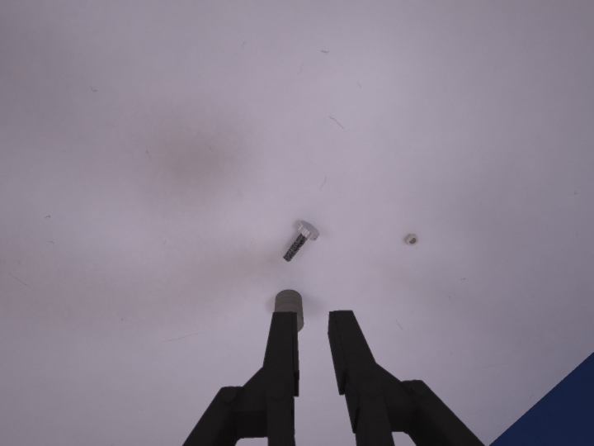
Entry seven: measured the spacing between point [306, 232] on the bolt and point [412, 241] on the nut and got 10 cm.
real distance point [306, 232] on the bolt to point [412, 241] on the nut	10 cm
